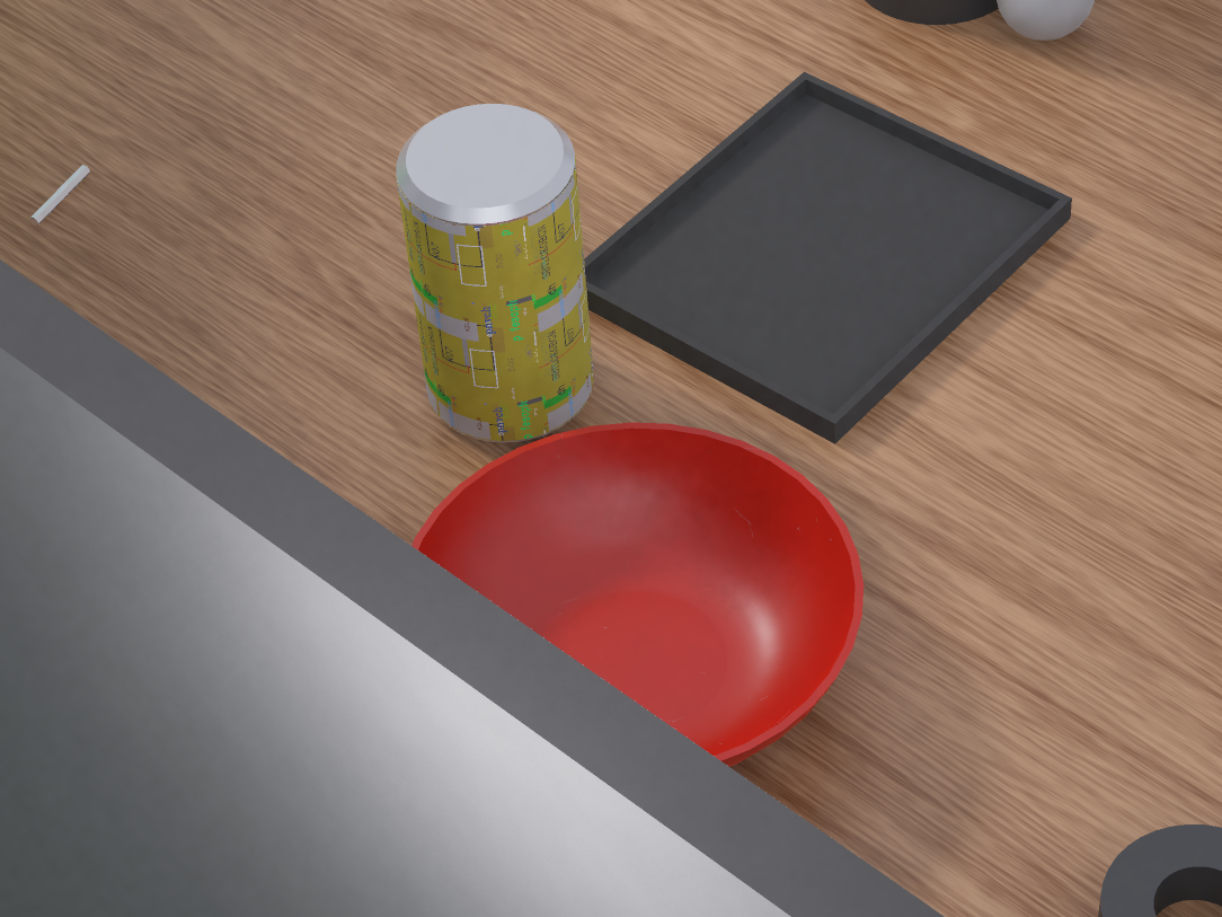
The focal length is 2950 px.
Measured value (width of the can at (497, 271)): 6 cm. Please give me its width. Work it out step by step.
True span ≈ 6.0 cm (as stated)
No estimate is needed, so the answer is 6.0 cm.
